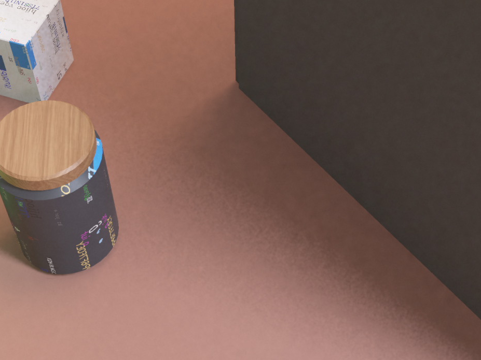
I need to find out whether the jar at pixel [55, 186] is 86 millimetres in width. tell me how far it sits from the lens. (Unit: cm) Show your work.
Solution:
Actual size ≈ 7.5 cm
Edges: (4, 206), (106, 167)
Apparent size = sqrt((106 - 4)^2 + (206 - 167)^2) = 109 px
Focal length ≈ 900 px
Depth = focal length * actual size / apparent size = 900 * 7.5 / 109 = 61.9 cm
